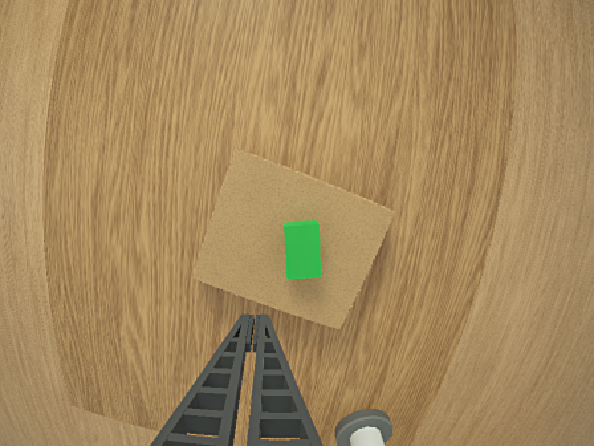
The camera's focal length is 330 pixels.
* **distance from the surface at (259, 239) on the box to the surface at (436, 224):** 21.4 cm
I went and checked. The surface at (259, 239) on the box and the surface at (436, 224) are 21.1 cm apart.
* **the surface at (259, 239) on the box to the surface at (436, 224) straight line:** 21.1 cm
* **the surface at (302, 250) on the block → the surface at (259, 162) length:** 9.5 cm
